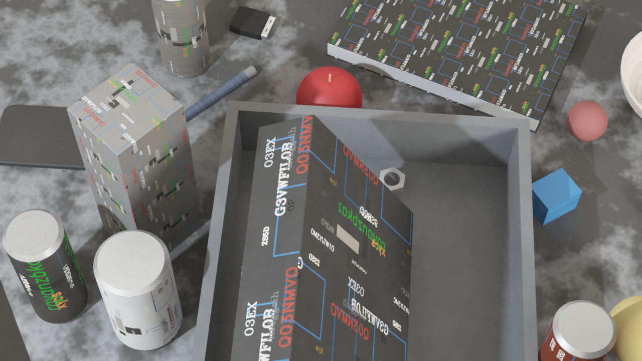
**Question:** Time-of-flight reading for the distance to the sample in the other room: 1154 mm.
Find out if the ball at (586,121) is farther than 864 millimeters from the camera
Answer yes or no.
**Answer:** yes

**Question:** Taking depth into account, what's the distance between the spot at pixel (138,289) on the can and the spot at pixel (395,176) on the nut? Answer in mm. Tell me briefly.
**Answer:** ~318 millimeters

